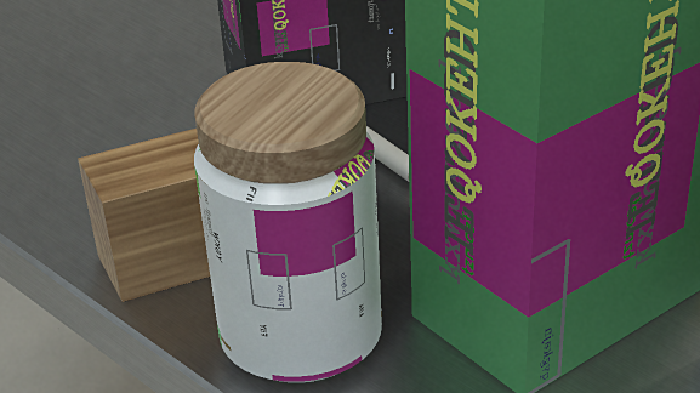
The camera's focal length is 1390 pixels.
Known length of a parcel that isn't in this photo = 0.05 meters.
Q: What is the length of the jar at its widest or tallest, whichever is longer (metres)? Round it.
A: 0.11 meters
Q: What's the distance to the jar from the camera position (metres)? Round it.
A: 0.45 meters
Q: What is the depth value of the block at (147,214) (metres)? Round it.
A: 0.52 meters
